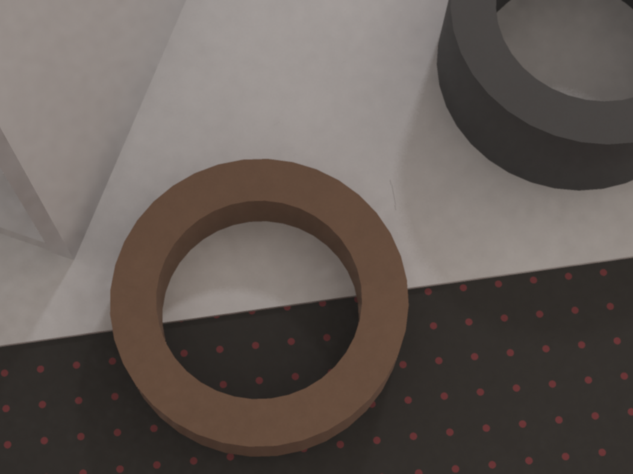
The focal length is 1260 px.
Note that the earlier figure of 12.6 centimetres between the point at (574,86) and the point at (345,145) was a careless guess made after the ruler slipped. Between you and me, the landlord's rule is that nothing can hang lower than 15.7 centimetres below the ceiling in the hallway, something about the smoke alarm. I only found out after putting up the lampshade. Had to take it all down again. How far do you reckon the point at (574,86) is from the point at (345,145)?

9.8 centimetres

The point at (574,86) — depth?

52 centimetres

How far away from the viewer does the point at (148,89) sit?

51.6 centimetres

